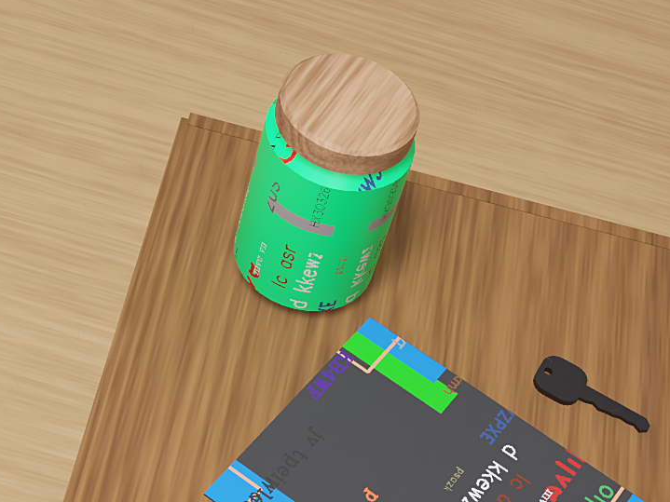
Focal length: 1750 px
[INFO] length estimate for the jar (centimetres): 11
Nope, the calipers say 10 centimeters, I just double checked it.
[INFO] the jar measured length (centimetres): 10
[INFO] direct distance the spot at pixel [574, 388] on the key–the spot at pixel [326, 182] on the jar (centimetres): 14
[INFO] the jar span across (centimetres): 5
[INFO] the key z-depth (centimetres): 68
